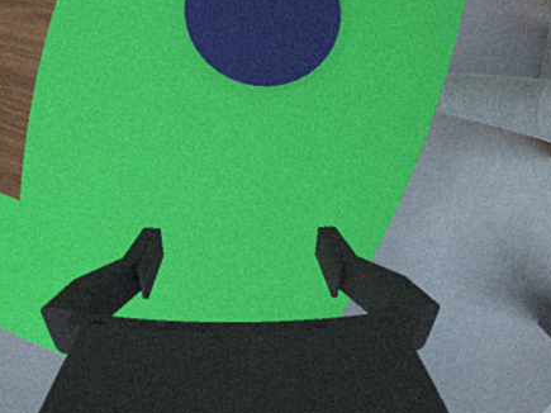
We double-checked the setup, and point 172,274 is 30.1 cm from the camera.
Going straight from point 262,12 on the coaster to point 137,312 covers 30.6 cm.
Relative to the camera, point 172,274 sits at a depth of 30.1 cm.
